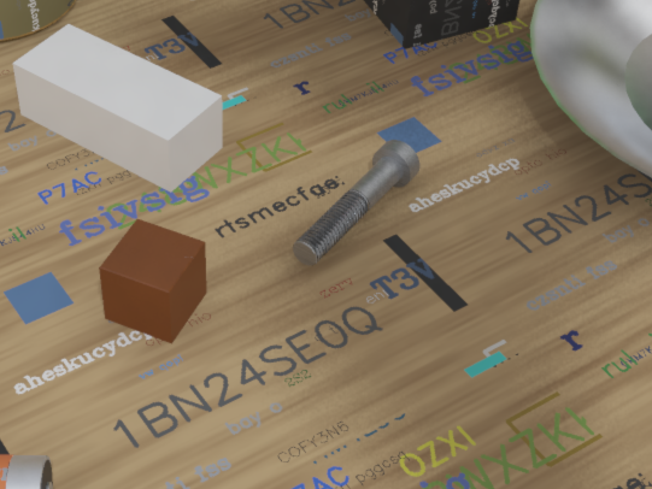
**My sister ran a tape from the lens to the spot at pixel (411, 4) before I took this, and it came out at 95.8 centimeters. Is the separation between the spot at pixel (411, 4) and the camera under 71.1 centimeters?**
no

